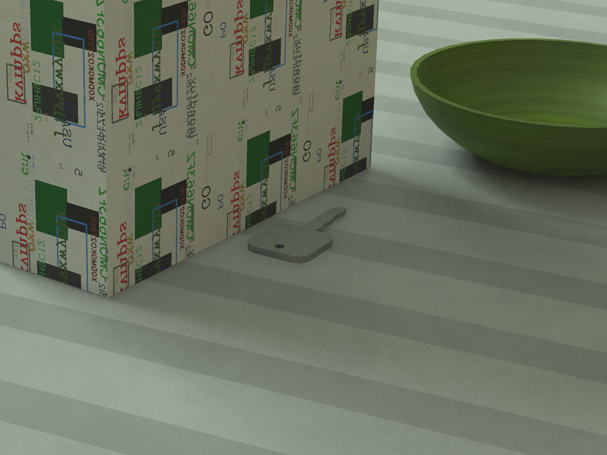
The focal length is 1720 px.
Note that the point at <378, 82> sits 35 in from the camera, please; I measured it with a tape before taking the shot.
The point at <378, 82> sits 35 in from the camera.
